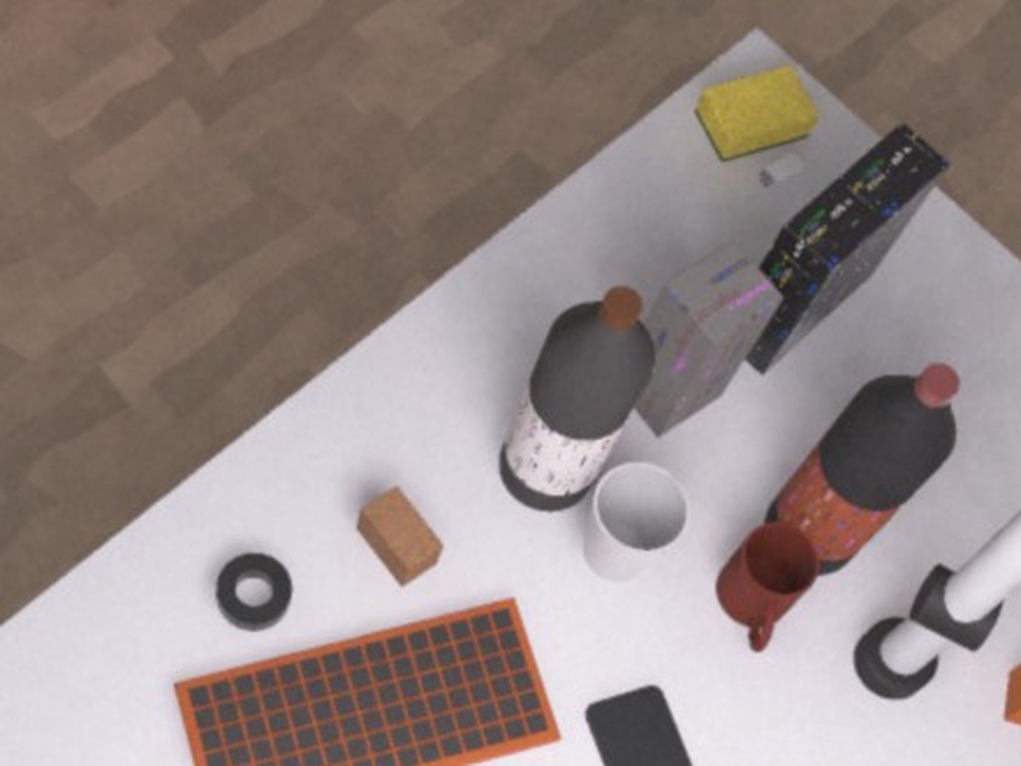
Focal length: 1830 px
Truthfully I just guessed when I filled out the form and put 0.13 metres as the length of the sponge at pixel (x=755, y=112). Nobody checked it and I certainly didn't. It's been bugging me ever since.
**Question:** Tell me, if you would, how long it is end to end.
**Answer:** 0.11 metres.

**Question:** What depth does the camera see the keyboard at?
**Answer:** 1.52 metres.

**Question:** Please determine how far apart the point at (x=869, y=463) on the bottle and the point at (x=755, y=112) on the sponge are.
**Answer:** 0.5 metres.

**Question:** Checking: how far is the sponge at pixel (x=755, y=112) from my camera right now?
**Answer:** 1.8 metres.

